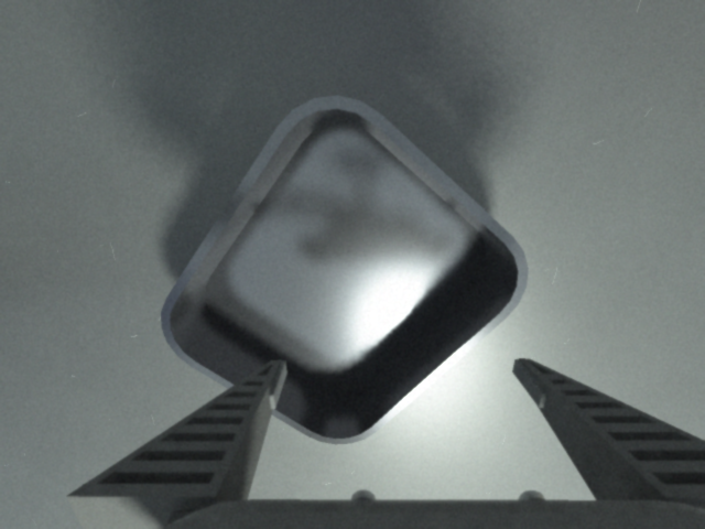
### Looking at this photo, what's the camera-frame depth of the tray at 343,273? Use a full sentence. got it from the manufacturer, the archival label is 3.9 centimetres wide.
The camera is separated from the tray at 343,273 by 19 centimetres.

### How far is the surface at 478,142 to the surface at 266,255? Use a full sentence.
The direct distance between the surface at 478,142 and the surface at 266,255 works out to 14.8 centimetres.

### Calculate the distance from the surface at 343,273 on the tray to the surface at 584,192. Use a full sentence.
Measured in 3D, the distance from the surface at 343,273 on the tray to the surface at 584,192 is 15.8 centimetres.

